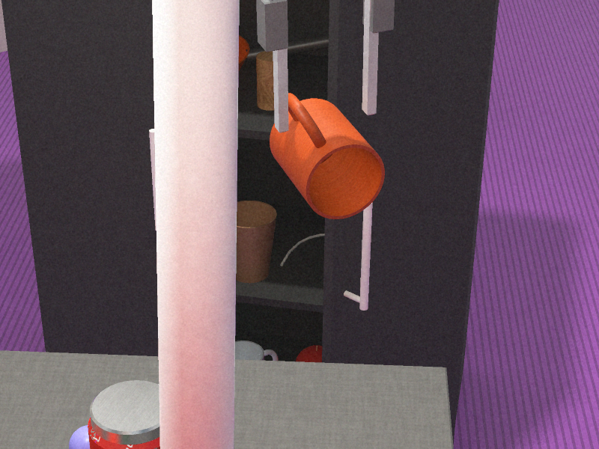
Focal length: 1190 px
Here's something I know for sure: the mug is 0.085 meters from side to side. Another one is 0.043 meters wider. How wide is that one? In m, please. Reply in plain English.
Going by the figure you gave, it's 0.128 meters.
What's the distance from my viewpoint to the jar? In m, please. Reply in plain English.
The camera is 1.277 meters from the jar.
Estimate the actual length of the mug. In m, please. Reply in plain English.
It's 0.126 meters long.
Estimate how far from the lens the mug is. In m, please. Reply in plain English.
The camera is 1.289 meters from the mug.
